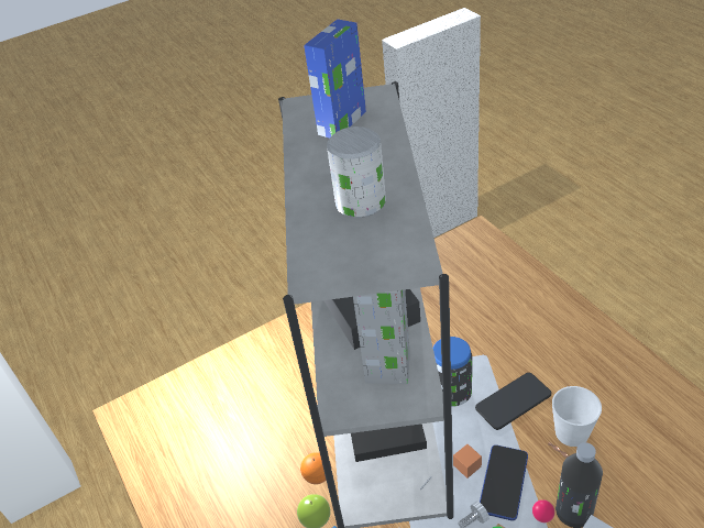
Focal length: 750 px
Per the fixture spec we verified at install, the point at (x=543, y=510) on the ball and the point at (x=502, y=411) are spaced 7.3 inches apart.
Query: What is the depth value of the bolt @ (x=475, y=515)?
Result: About 40.8 inches
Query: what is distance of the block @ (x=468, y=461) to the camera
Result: About 42.8 inches
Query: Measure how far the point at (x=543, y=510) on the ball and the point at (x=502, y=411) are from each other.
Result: 7.3 inches
